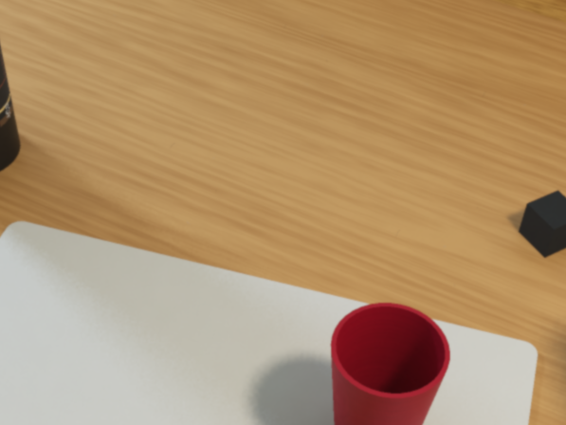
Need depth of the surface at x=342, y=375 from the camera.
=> 54.1 cm
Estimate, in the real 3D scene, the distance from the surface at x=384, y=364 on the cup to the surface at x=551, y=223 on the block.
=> 21 cm
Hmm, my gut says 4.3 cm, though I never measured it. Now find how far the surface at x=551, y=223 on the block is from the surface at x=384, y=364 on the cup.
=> 21 cm
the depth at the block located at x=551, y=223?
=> 73.9 cm
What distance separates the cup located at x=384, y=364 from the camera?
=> 60.9 cm
